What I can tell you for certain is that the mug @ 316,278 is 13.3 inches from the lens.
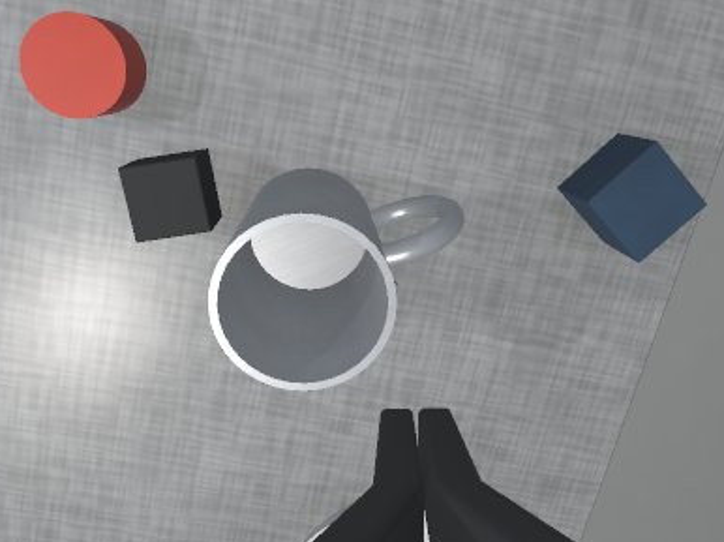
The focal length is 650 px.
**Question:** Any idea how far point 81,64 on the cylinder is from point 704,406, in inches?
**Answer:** About 53.2 inches.

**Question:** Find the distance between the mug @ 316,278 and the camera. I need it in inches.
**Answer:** 13.3 inches.

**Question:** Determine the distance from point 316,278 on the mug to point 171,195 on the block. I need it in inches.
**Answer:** About 3.4 inches.

